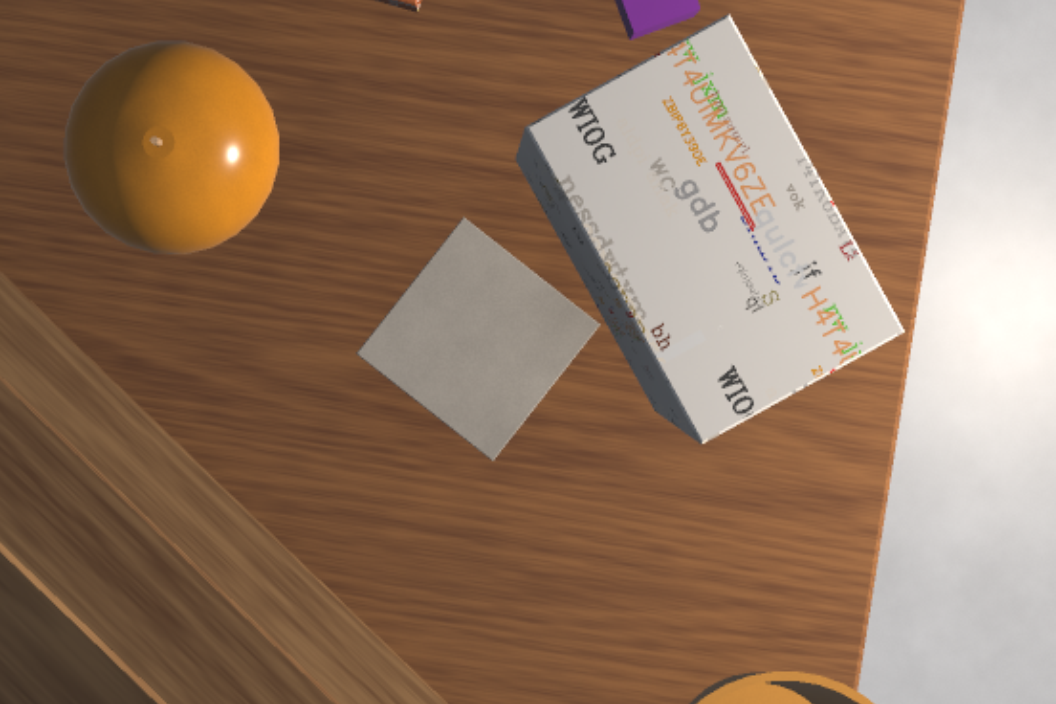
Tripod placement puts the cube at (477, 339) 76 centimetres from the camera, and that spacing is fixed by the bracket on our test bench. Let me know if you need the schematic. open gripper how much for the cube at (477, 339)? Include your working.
Depth ≈ 76.0 cm, as given
Edges: (409, 285), (546, 392)
Span in pixels = √((546 - 409)² + (392 - 285)²) = 174 px
Focal length ≈ 2290 px
Physical span = depth · span in pixels / focal length = 76.0 · 174 / 2290 = 5.8 cm
